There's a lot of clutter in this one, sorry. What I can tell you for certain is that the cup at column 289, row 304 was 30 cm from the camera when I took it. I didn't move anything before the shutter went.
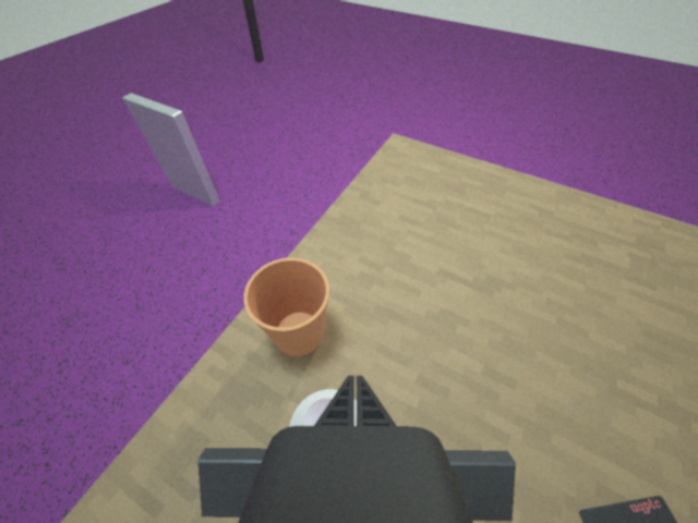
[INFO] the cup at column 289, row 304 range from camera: 30 cm
